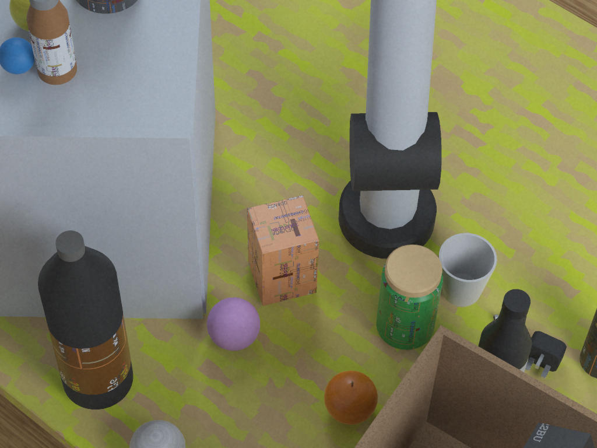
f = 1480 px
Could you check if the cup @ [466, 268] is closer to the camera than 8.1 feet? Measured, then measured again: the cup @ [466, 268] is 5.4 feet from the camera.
yes
